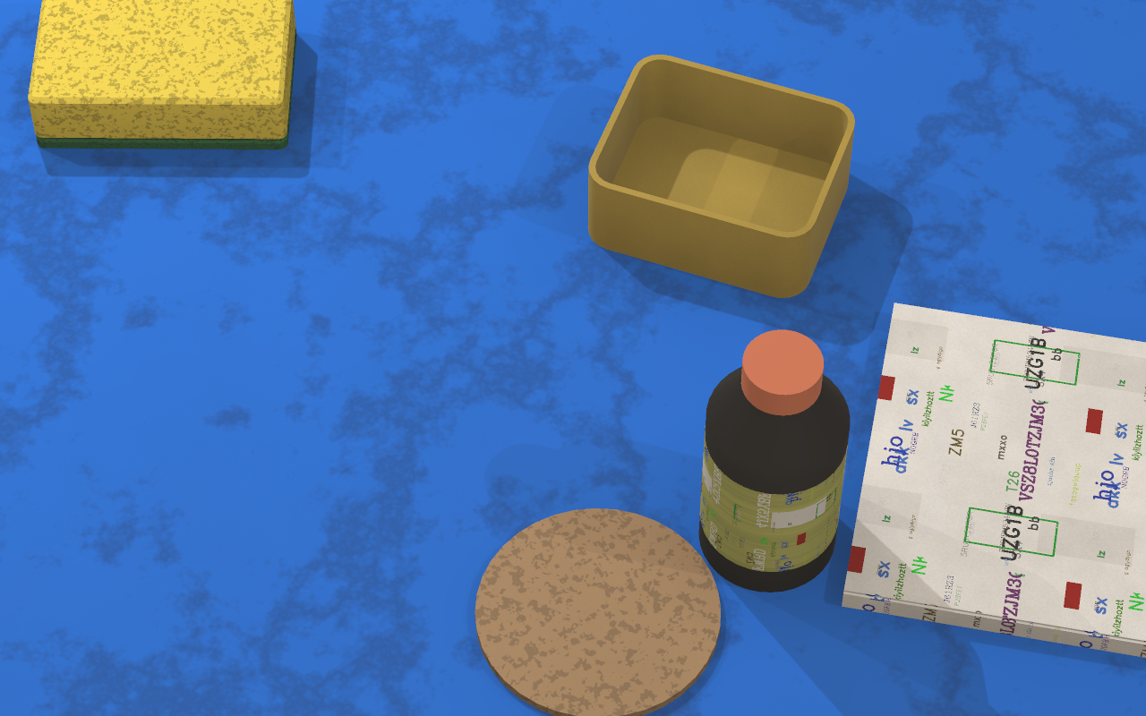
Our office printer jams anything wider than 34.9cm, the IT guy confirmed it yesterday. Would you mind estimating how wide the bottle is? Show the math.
Depth ≈ 118.8 cm
Opposite edges: (704, 454), (844, 468)
Apparent span = √((844 − 704)² + (468 − 454)²) = 141 px
Focal length ≈ 3140 px
Real span = depth × apparent span ÷ focal length = 118.8 × 141 ÷ 3140 = 5.3 cm
